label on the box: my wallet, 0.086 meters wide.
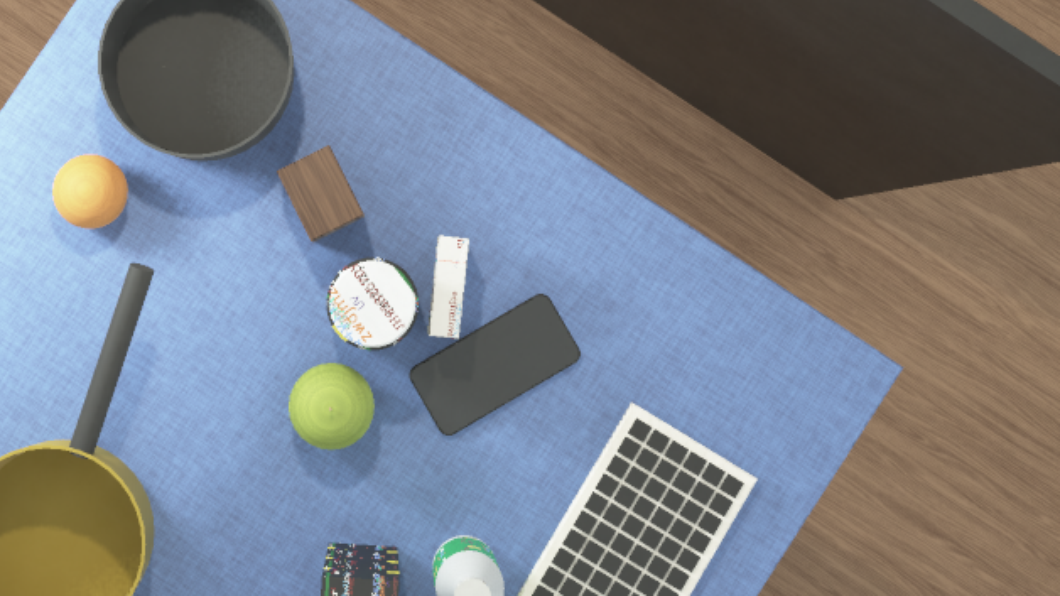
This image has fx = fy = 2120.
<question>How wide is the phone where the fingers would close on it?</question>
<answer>0.07 meters.</answer>
